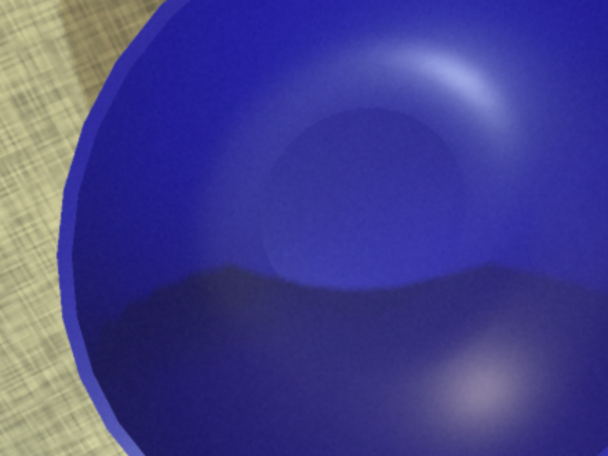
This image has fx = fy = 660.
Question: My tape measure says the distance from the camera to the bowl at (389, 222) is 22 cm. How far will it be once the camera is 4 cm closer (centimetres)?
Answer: 18

